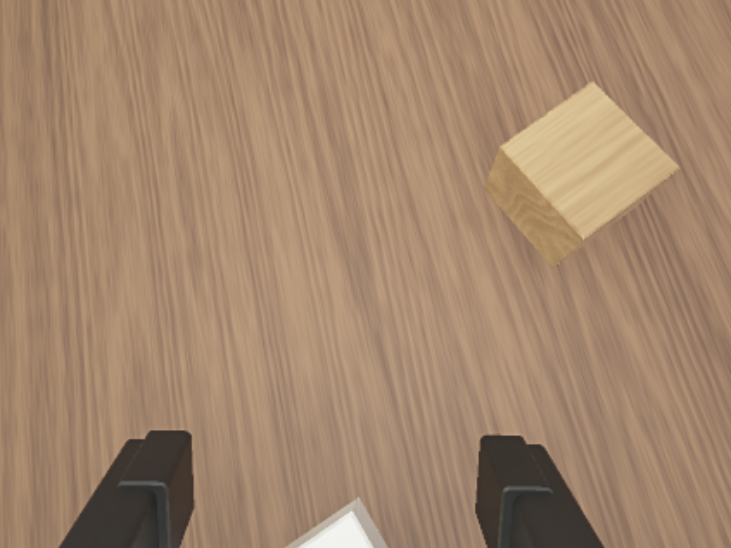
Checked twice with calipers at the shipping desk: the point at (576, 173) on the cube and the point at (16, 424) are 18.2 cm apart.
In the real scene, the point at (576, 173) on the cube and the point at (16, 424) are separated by 18.2 cm, point to point.
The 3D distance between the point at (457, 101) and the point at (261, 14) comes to 8.1 cm.
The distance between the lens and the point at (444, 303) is 18.7 cm.
